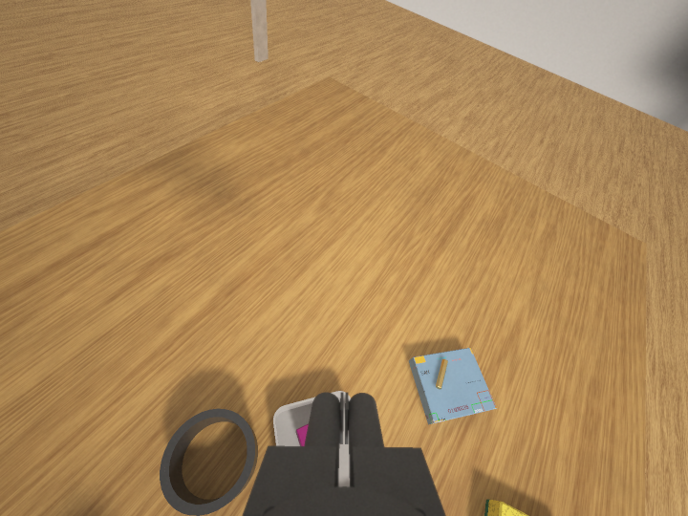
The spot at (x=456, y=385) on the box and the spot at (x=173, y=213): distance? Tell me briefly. 553 mm or so.
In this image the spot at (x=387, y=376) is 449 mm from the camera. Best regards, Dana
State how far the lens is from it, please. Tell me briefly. That's 449 mm.
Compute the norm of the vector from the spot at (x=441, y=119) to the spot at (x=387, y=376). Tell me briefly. It comes to 2450 mm.
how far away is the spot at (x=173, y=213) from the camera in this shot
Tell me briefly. It's 552 mm away.
